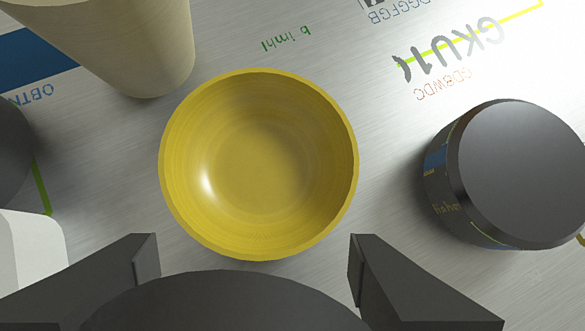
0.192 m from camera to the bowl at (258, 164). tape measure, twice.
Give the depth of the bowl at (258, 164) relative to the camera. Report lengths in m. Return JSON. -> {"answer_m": 0.192}
